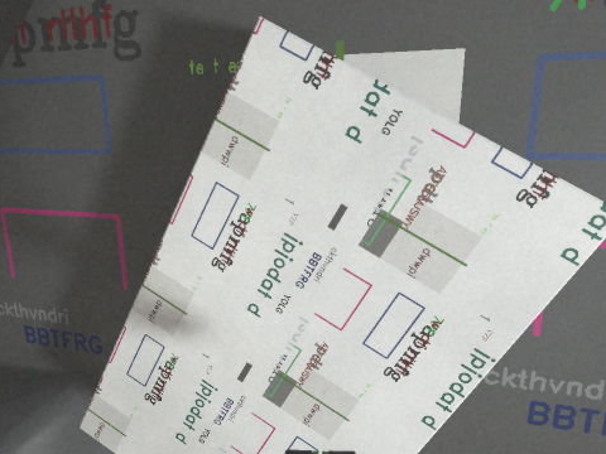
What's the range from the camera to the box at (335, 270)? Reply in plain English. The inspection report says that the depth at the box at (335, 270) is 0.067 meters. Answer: That's 0.067 meters.
